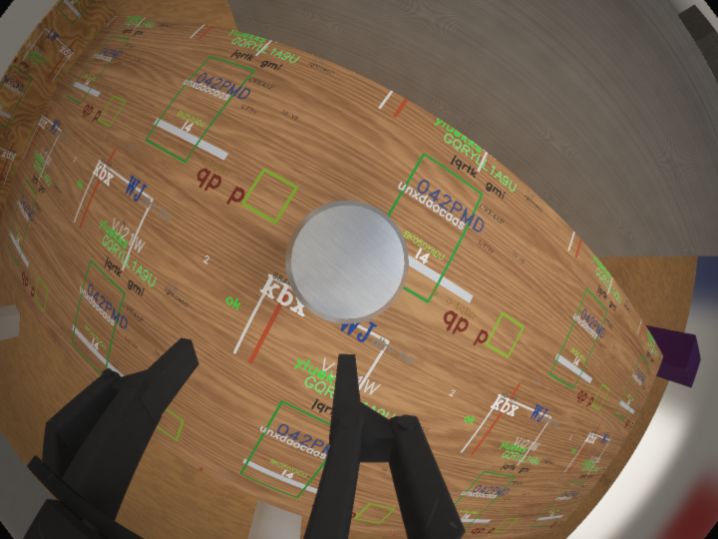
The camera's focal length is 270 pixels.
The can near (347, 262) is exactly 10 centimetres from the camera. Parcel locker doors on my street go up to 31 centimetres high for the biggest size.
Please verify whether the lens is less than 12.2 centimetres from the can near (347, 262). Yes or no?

Yes

